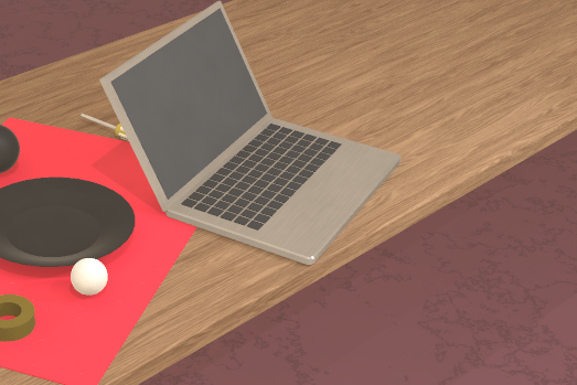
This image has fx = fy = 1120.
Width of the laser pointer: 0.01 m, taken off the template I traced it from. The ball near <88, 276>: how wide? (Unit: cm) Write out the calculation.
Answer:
Depth ~ 127.5 cm
Edges: (71, 276), (107, 276)
Size in the image = 107 - 71 = 36 px
Physical size = depth * size in the image / focal length = 127.5 * 36 / 1120 = 4.1 cm
